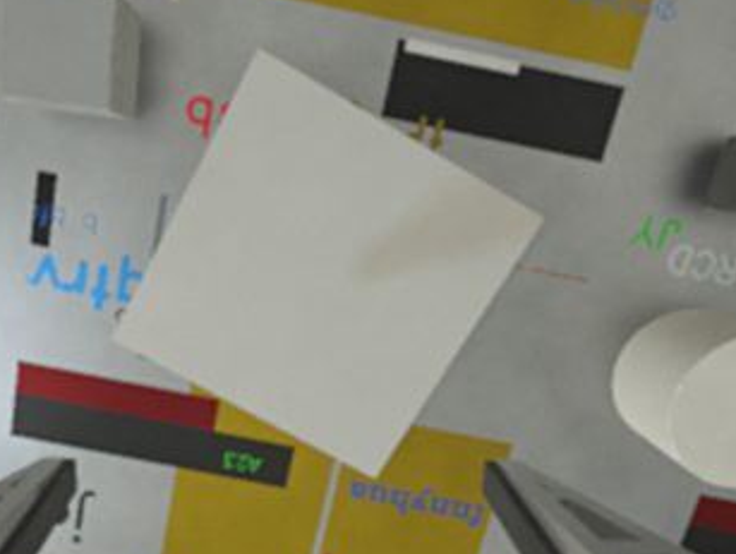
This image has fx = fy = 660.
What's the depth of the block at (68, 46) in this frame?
In camera coordinates, the block at (68, 46) has a depth of 16.2 cm.

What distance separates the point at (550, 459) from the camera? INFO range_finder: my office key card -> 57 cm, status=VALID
Relative to the camera, the point at (550, 459) sits at a depth of 22.4 cm.

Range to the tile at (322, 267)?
The depth at the tile at (322, 267) is 19.8 cm.

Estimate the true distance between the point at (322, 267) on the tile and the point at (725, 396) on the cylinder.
From the point at (322, 267) on the tile to the point at (725, 396) on the cylinder it is 11.5 cm.

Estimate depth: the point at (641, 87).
The depth of the point at (641, 87) is 21 cm.

